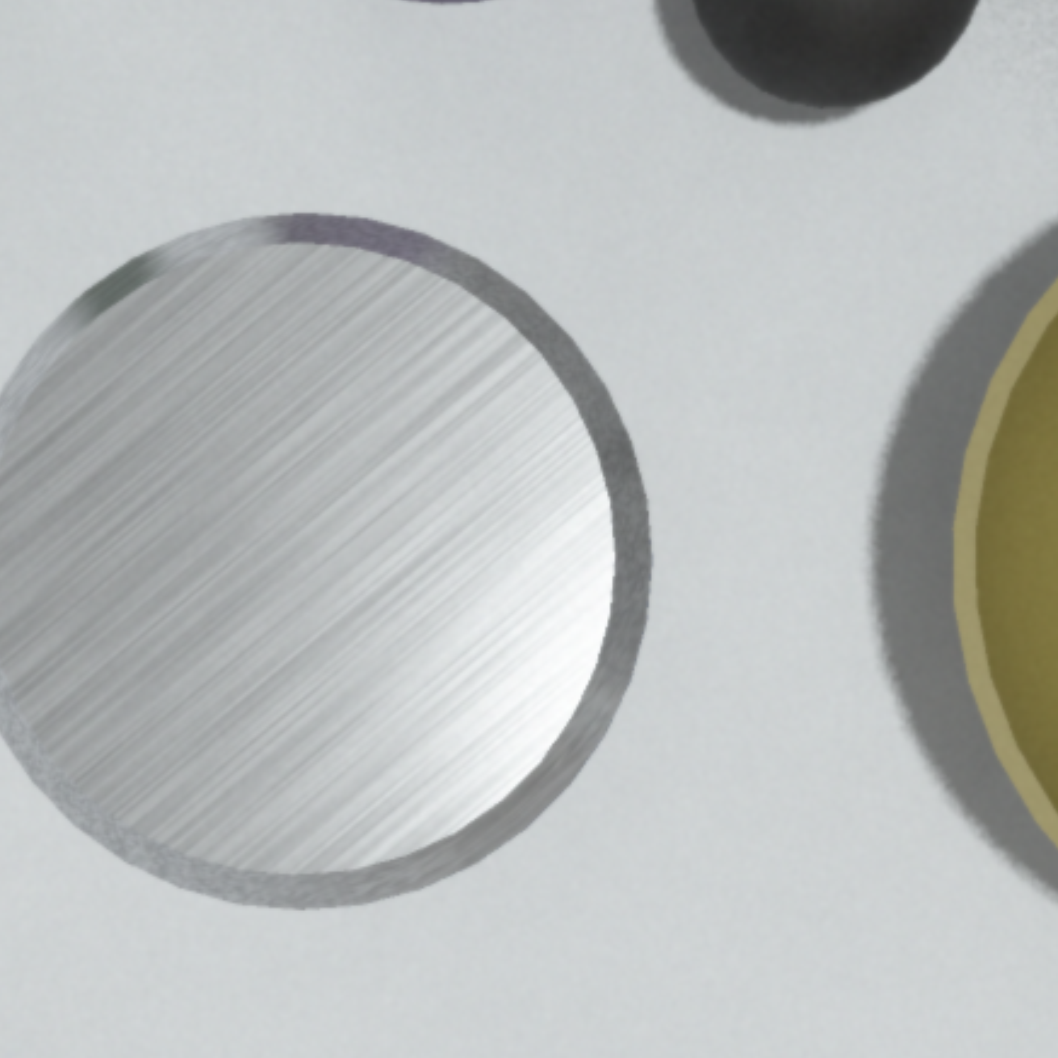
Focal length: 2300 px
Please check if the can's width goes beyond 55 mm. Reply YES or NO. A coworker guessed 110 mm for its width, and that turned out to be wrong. YES
